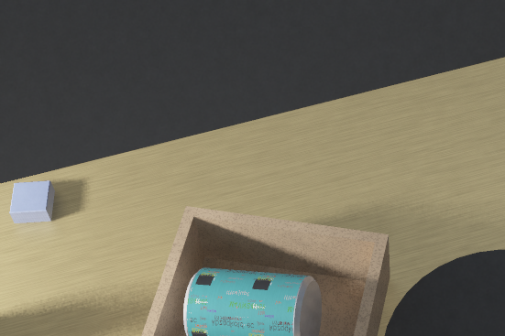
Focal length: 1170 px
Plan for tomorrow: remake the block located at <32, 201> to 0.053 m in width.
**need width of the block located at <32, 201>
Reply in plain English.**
The block located at <32, 201> has a width of 0.043 m.

